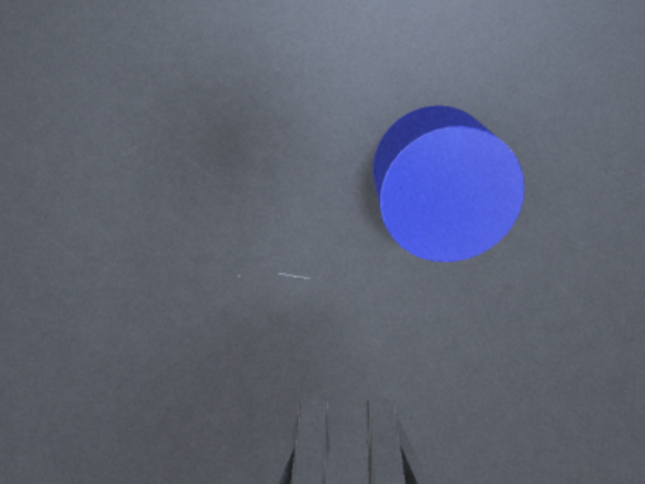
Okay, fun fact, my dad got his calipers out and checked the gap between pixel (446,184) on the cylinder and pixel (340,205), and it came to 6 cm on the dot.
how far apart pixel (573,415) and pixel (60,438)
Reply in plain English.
The distance from pixel (573,415) to pixel (60,438) is 29 cm.
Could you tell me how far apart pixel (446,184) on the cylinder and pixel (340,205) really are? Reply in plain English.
Pixel (446,184) on the cylinder and pixel (340,205) are 6 cm apart.
